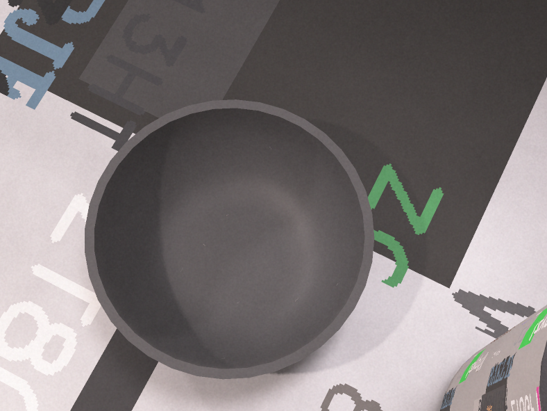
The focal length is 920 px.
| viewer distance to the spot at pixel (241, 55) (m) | 0.34 |
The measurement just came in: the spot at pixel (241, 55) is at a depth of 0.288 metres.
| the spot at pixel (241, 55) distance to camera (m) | 0.288 |
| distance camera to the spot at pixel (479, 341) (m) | 0.262 |
